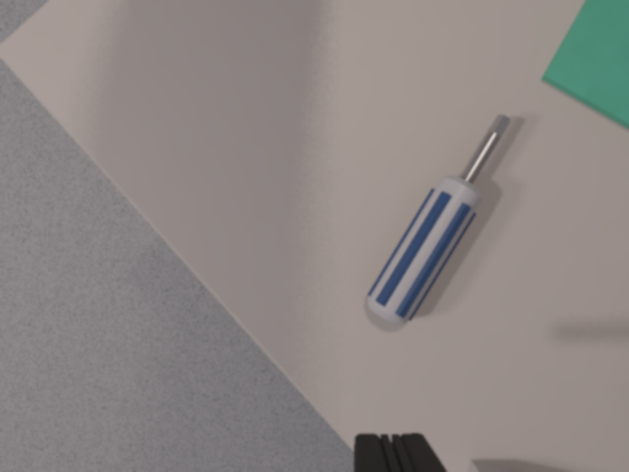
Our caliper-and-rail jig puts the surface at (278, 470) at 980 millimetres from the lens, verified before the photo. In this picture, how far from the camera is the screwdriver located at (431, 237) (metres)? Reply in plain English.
0.216 metres.
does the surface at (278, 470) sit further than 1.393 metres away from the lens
No
